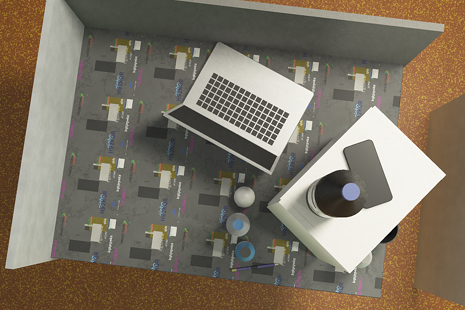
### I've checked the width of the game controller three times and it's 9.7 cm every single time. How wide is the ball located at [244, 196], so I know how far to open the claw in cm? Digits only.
6.1

